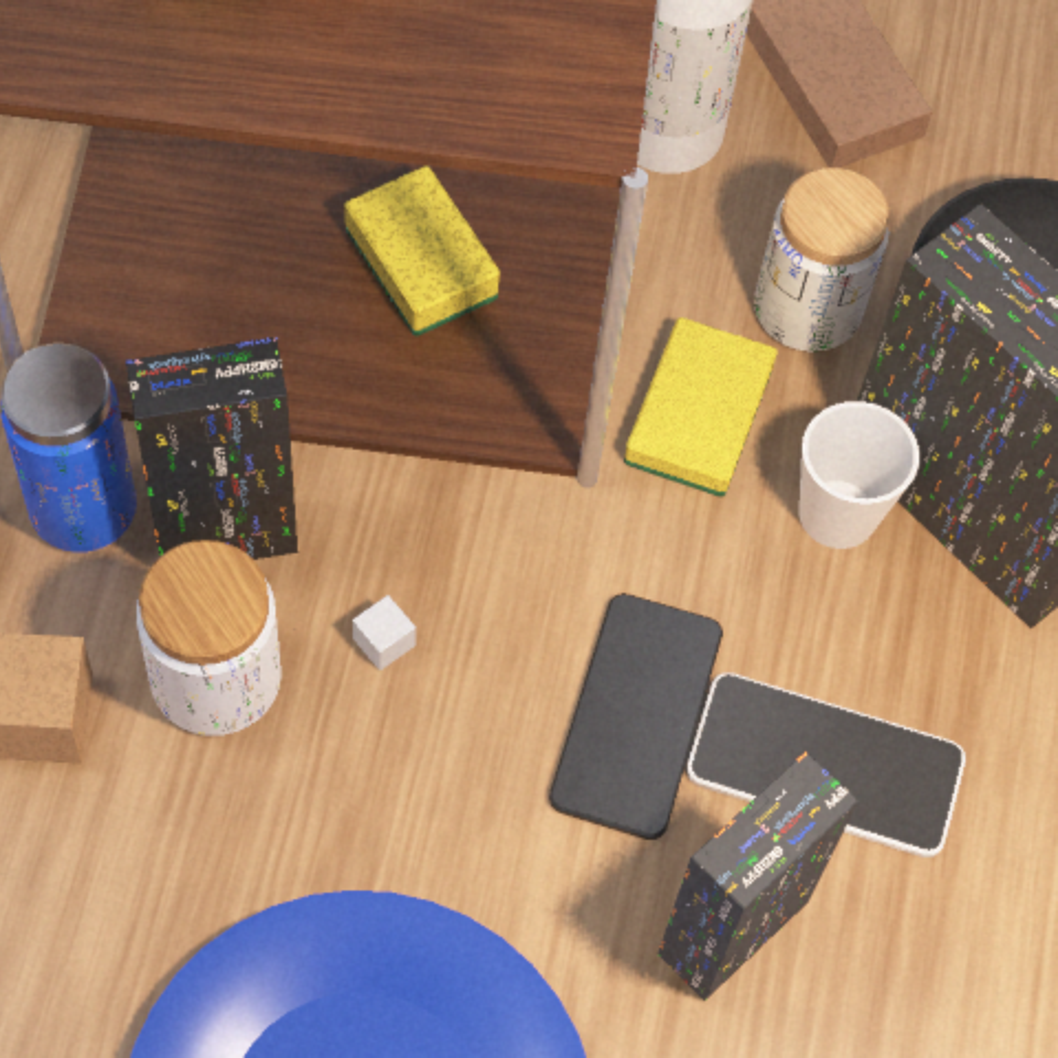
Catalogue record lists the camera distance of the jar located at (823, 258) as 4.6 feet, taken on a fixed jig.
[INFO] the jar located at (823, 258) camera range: 4.6 feet
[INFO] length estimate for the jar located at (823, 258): 0.4 feet
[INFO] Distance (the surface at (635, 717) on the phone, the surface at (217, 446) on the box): 0.9 feet
